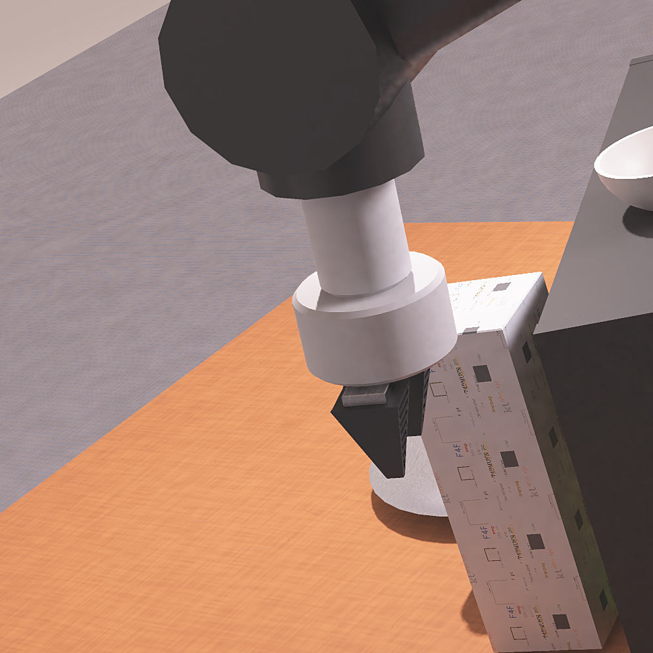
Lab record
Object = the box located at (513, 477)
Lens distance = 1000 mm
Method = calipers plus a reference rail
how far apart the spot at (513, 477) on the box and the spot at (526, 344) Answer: Approx. 64 mm
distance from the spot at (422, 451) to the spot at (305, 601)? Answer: Approx. 147 mm
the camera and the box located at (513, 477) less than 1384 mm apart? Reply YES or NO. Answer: YES
